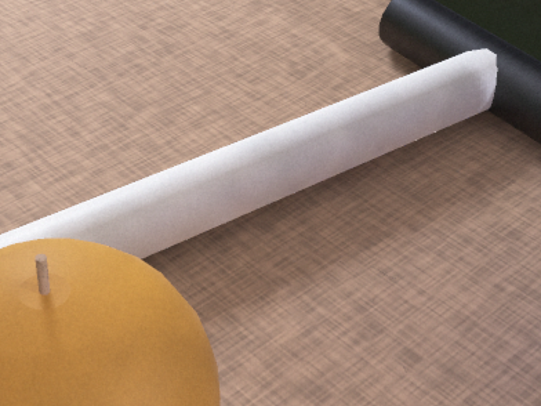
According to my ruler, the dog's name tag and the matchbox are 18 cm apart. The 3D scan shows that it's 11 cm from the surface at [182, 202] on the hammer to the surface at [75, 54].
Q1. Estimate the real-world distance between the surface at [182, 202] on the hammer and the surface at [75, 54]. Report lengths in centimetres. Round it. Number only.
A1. 11

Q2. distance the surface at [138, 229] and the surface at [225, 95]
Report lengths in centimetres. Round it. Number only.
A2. 9

